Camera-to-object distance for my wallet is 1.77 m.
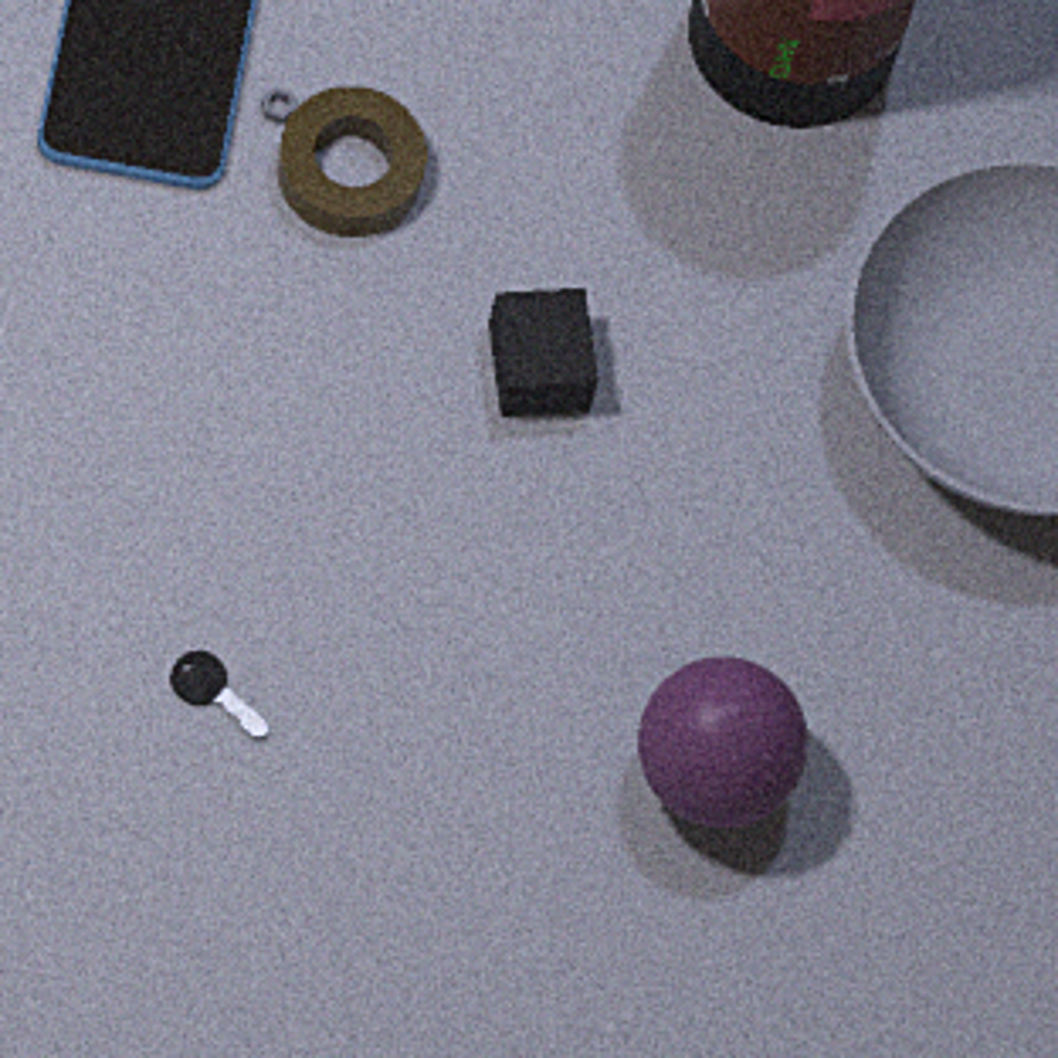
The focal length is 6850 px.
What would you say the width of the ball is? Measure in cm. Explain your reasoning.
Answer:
Distance from the camera ≈ 264.1 cm
Endpoints: (639, 742), (805, 742)
Span in pixels = 805 − 639 = 166 px
Real span = distance from the camera × span in pixels / focal length = 264.1 × 166 / 6850 = 6.4 cm
